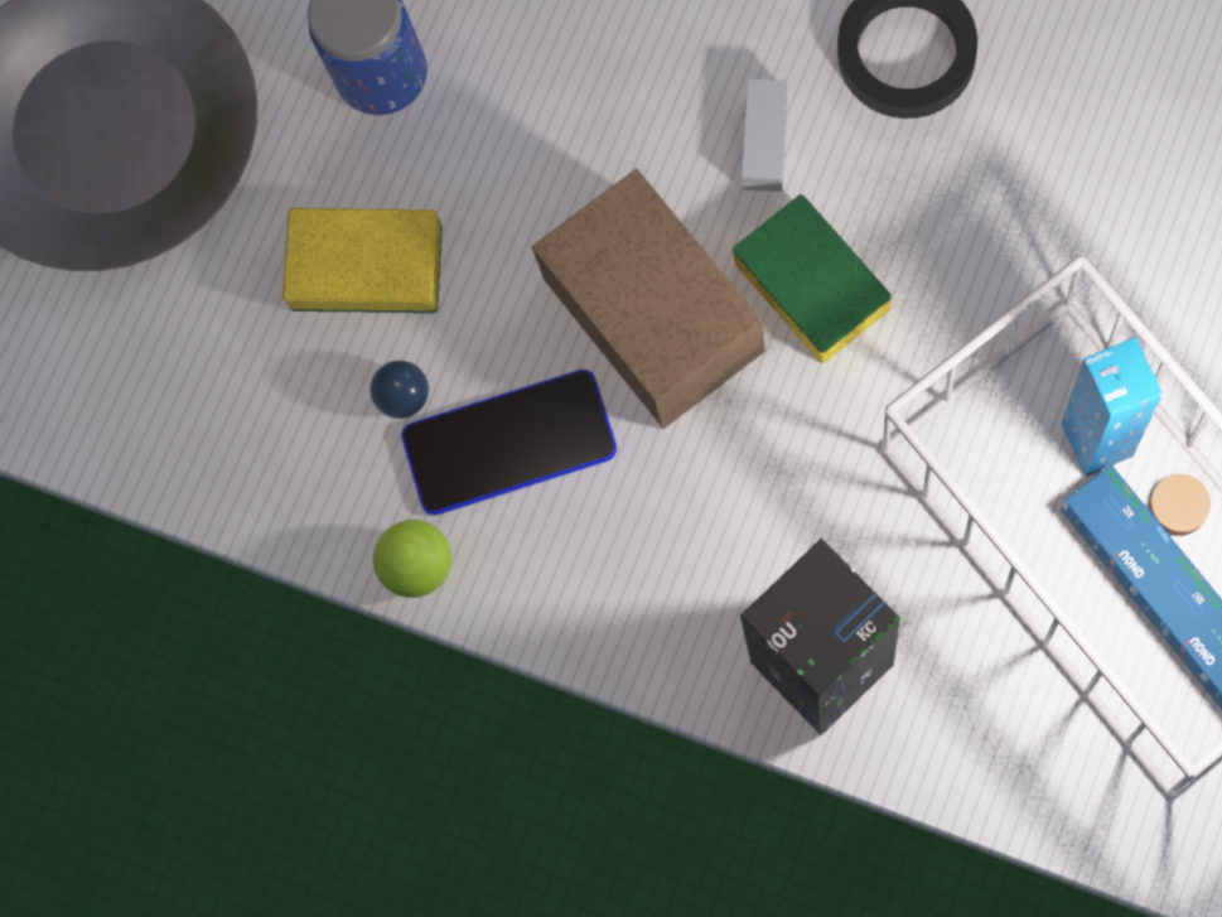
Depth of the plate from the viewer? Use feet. 6.6 feet.
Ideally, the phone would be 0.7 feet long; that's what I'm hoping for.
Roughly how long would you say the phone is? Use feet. 0.5 feet.
